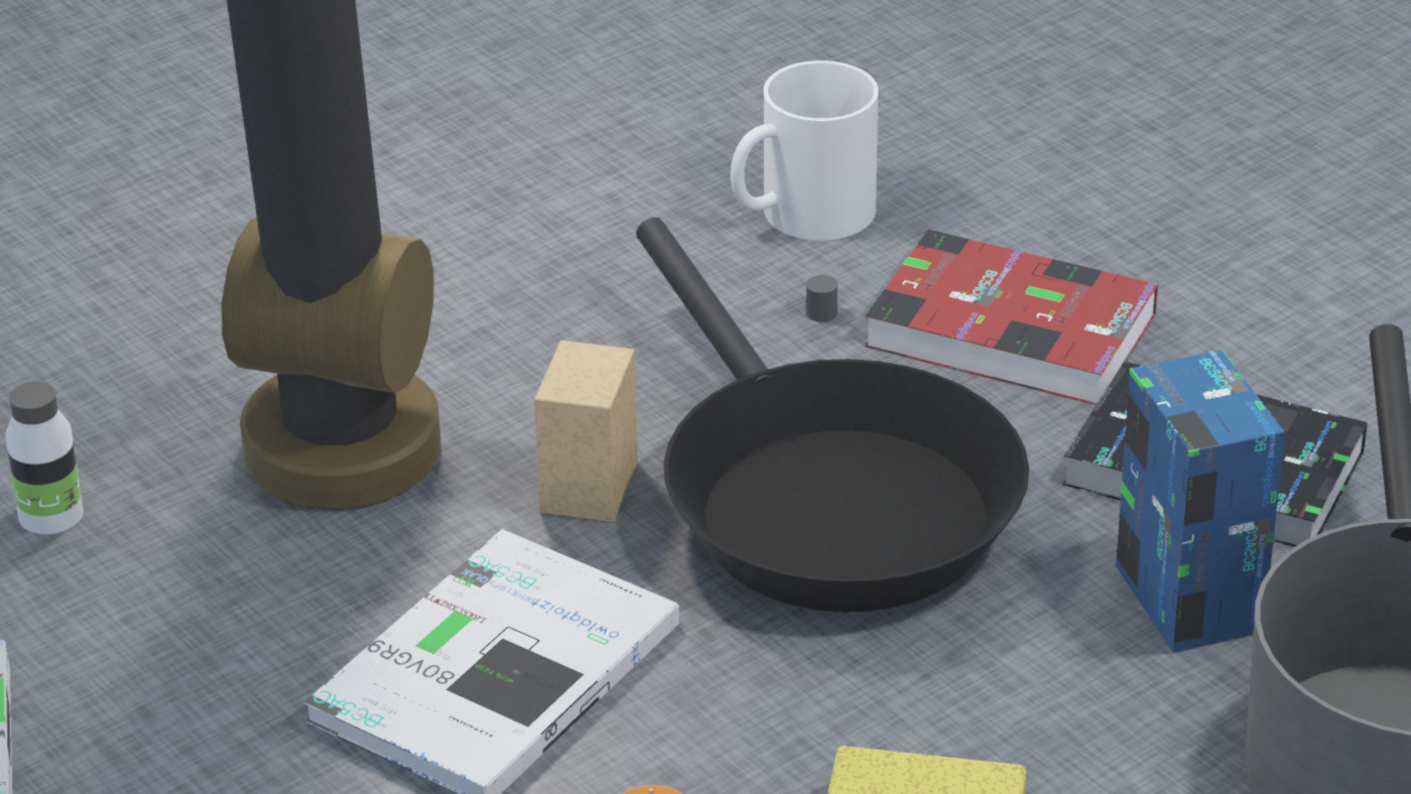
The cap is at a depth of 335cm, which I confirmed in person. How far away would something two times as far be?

That comes to 670cm.

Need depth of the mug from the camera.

342cm.

